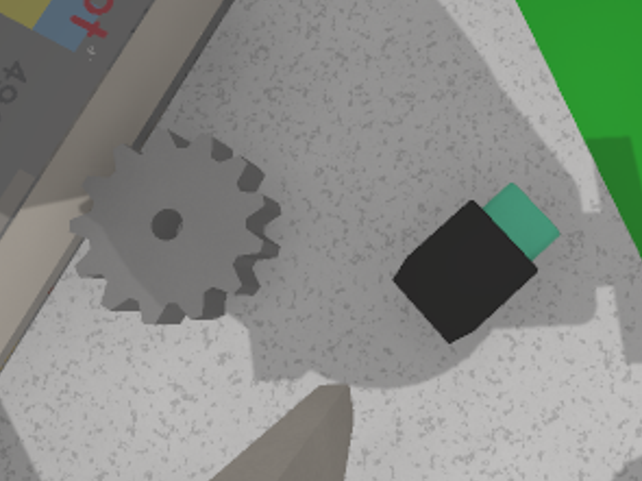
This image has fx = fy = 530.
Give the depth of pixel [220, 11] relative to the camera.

approximately 15.3 centimeters

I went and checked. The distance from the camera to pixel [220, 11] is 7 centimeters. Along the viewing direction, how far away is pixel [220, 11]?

7 centimeters

